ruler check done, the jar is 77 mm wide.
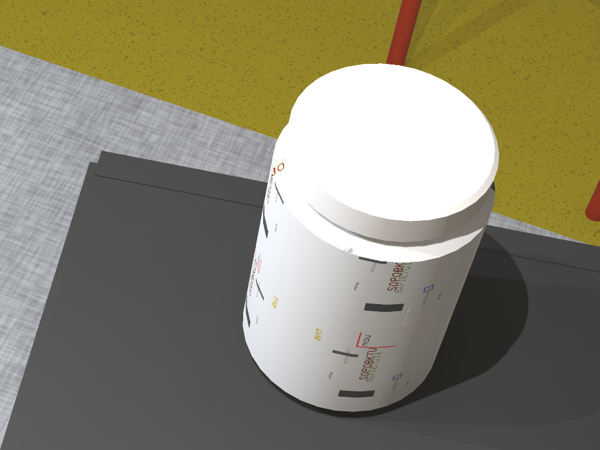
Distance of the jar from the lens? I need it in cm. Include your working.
True size ~ 7.7 cm (as stated)
Edges: (264, 199), (466, 275)
Size in the image = sqrt((466 - 264)**2 + (275 - 199)**2) = 216 px
Focal length ~ 1390 px
Depth = focal length * true size / size in the image = 1390 * 7.7 / 216 = 49.6 cm
